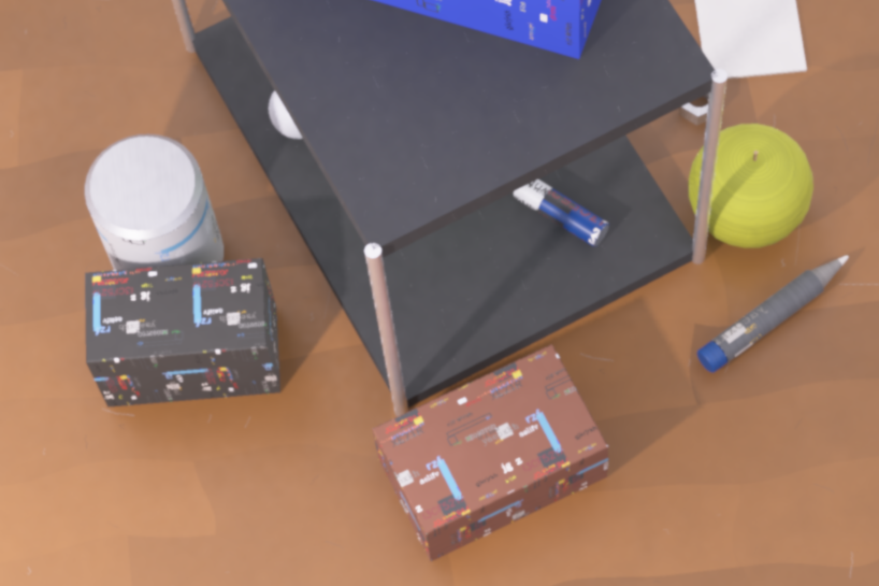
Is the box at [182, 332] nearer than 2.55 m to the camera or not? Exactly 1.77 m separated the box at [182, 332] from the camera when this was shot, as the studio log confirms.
yes

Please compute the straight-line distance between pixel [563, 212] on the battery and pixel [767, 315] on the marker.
Straight line: 0.18 m.

